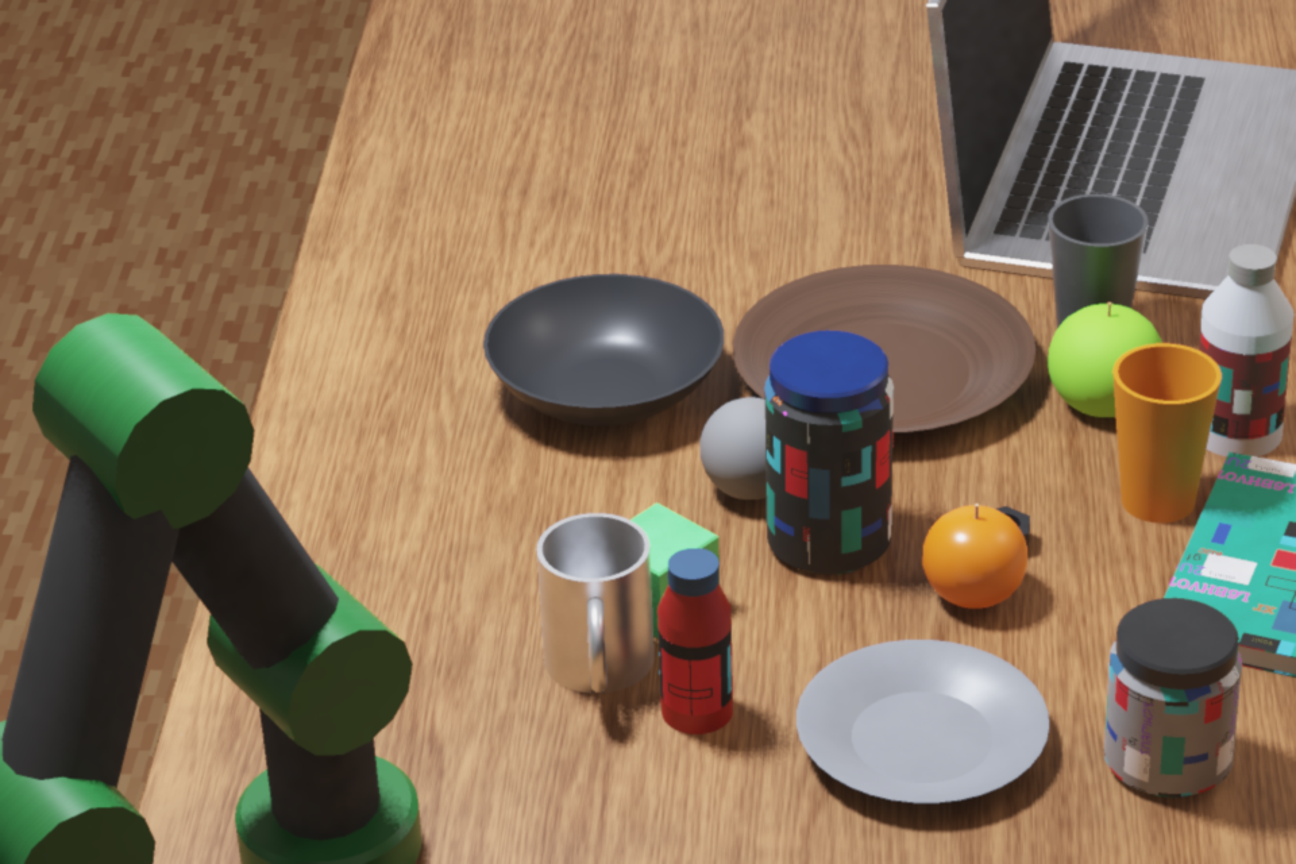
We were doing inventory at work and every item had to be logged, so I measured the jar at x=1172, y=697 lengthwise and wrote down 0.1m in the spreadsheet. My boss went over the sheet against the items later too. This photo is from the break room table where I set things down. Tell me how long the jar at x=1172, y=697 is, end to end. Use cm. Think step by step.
Real span = 10.0 cm (your figure)
So the length is 10.0 cm.
